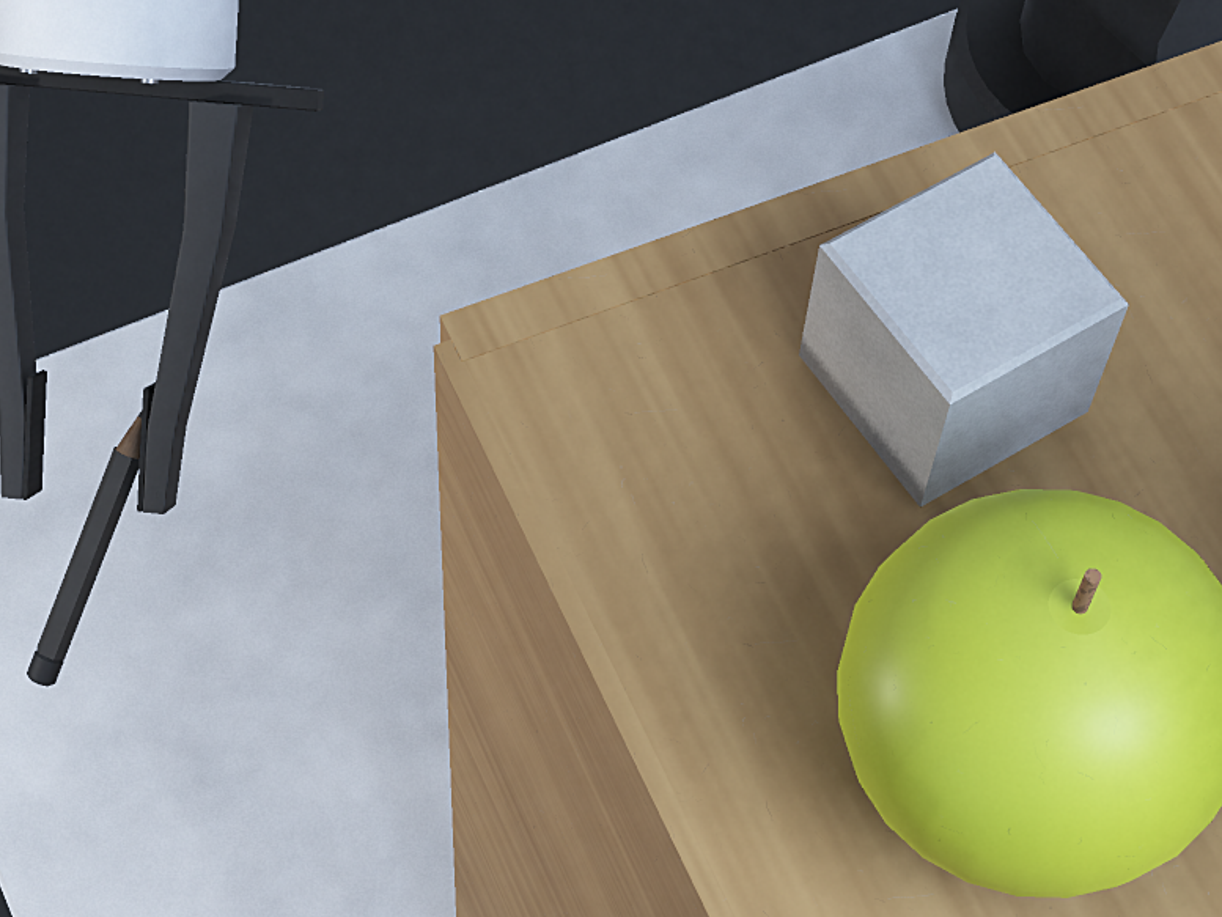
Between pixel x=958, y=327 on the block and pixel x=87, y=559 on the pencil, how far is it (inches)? 14.7
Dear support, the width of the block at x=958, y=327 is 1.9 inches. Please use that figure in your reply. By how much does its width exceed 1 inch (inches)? 0.9
